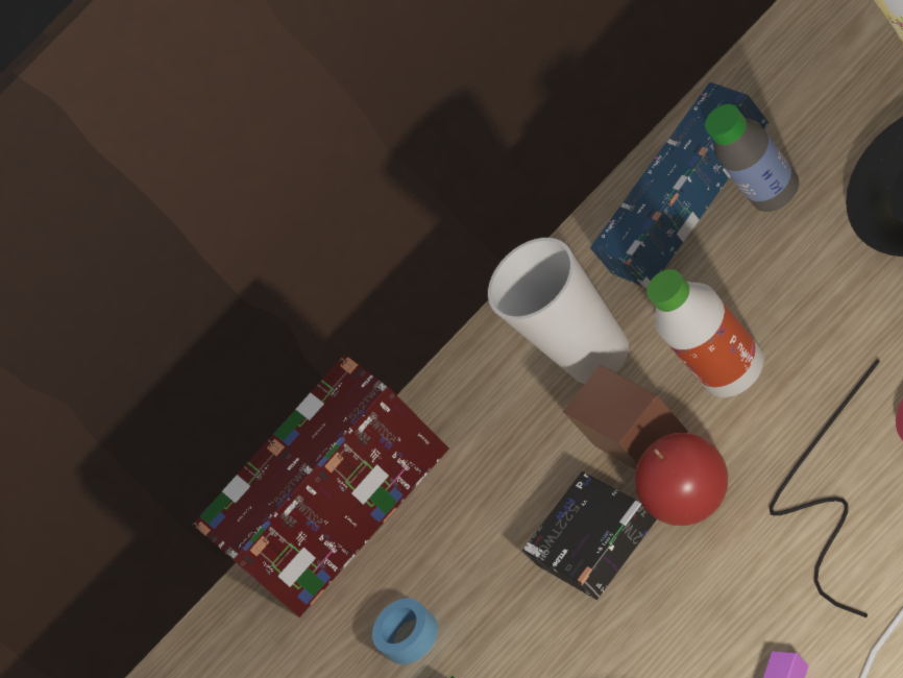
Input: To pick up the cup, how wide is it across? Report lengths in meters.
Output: 0.07 m
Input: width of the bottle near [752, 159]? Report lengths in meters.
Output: 0.04 m
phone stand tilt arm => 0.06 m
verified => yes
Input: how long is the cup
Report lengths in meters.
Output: 0.12 m
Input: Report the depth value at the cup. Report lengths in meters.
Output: 2.43 m
